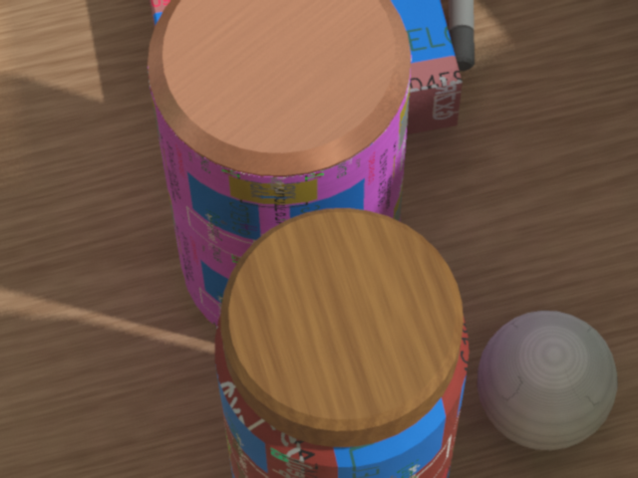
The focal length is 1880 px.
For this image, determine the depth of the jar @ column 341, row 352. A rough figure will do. around 0.43 metres
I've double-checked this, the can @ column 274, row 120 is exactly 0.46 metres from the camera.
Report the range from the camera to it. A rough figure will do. 0.46 metres
